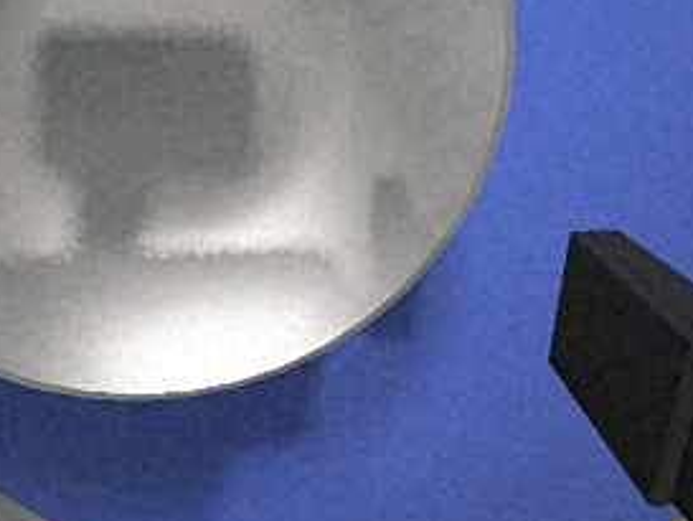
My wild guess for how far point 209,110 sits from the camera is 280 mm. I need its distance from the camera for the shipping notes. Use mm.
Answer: 202
